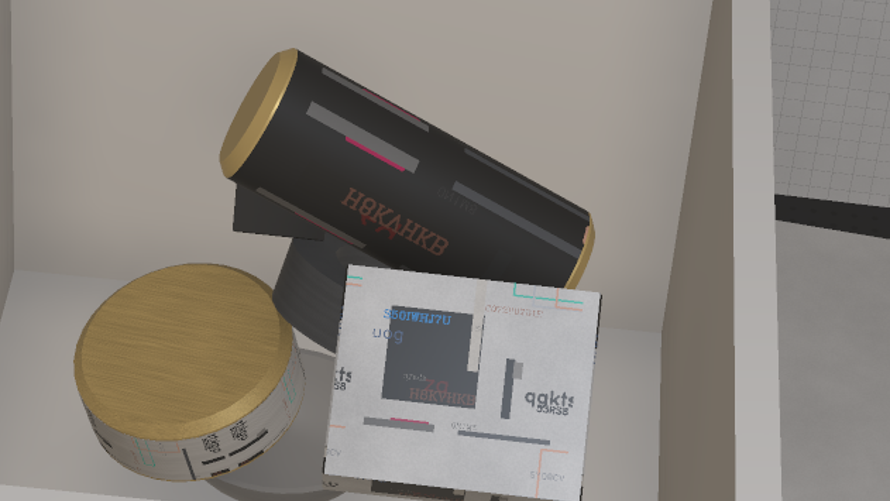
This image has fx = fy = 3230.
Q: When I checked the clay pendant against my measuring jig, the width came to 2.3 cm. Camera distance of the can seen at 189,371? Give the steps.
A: Physical span: about 8.4 cm
Edges: (86, 412), (294, 331)
Apparent span = sqrt((294 - 86)^2 + (412 - 331)^2) = 223 px
Depth = focal length * physical span / apparent span = 3230 * 8.4 / 223 = 121.7 cm
